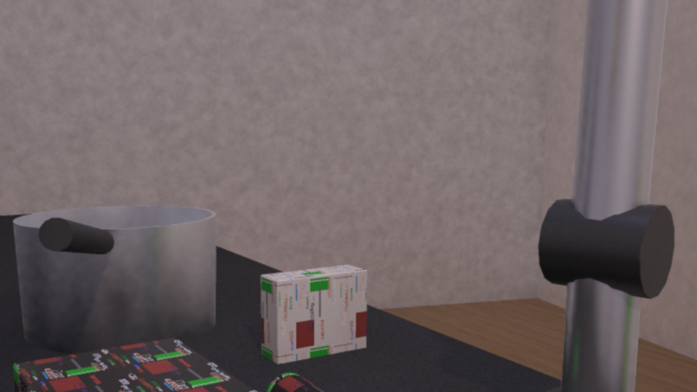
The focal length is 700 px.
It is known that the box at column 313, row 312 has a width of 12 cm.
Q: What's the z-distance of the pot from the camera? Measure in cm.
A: 77.8 cm
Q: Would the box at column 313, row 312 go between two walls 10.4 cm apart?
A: no
